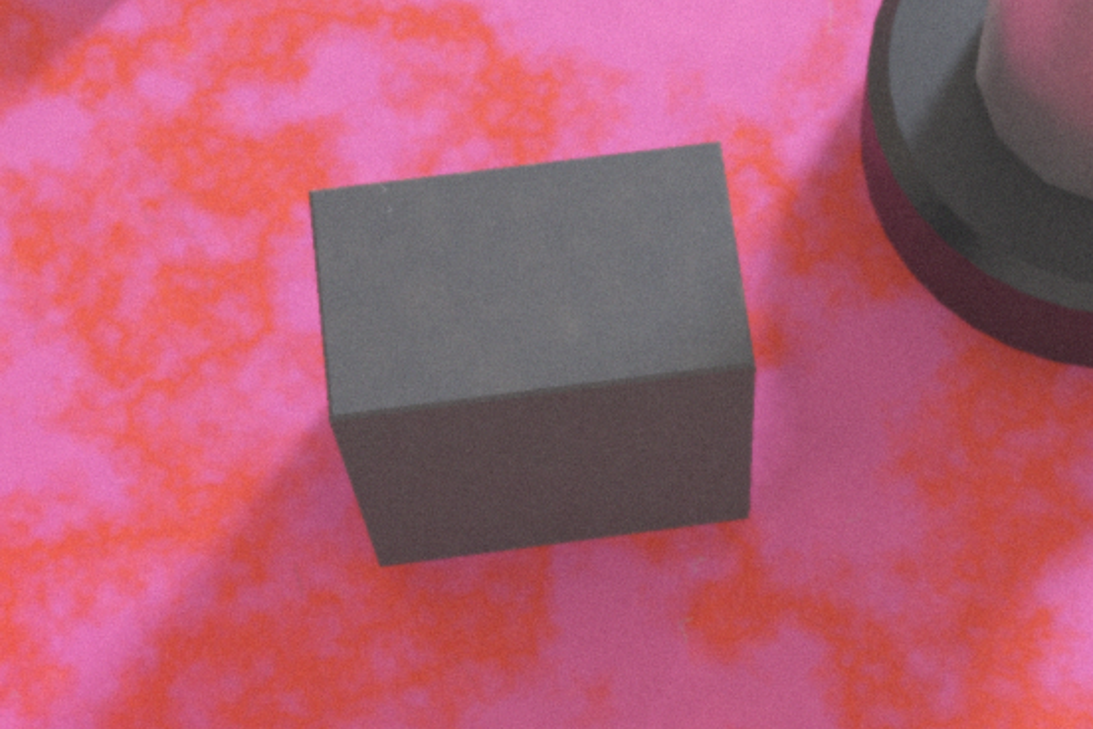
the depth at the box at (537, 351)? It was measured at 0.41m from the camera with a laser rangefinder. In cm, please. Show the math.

Depth = 41.0 cm (given)
So the depth is 41.0 cm.
